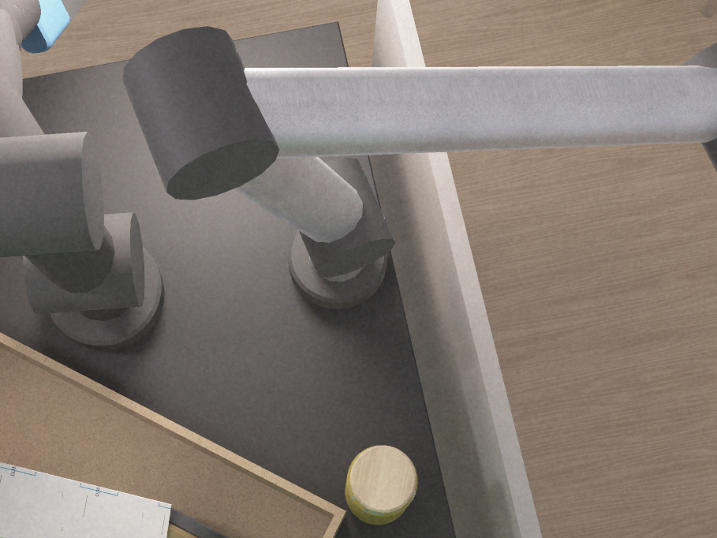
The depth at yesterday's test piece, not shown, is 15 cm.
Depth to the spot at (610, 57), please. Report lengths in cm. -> 246.1 cm
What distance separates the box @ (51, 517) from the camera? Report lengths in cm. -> 109 cm
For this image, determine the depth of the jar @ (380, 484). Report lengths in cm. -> 115 cm
